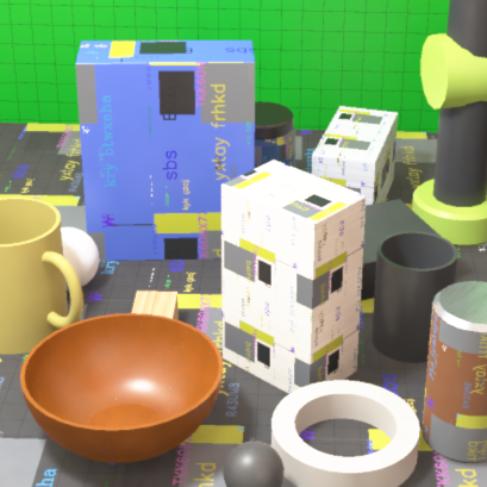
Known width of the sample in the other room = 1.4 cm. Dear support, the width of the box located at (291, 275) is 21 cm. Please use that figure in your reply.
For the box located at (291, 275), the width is 21 cm.
